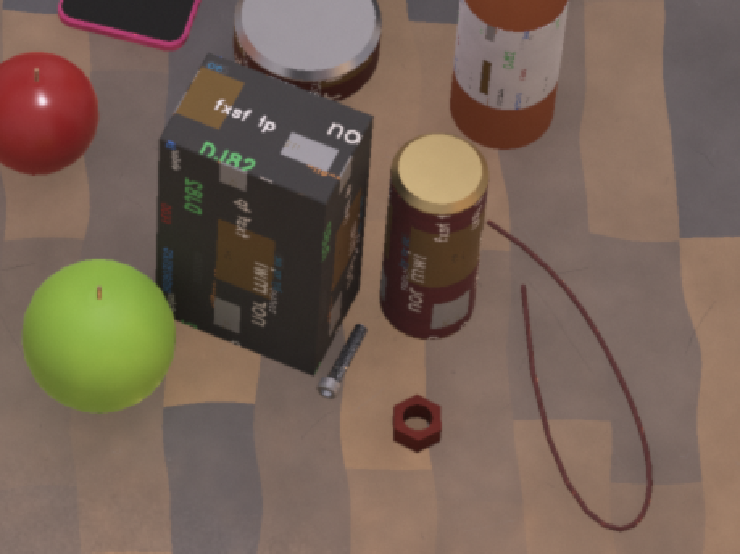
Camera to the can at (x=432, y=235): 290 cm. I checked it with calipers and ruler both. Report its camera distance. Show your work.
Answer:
Distance ~ 290.0 cm (as stated)
There's nothing to calculate: the depth is 290.0 cm.
